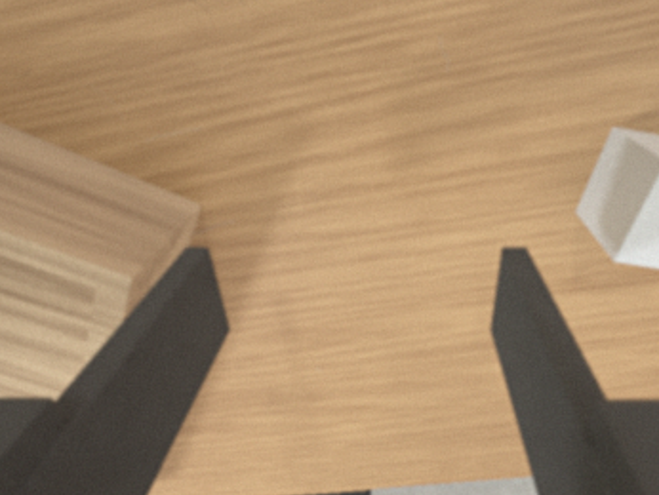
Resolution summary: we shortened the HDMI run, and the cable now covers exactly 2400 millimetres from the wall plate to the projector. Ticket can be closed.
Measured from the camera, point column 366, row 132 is 114 millimetres away.
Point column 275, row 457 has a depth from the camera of 205 millimetres.
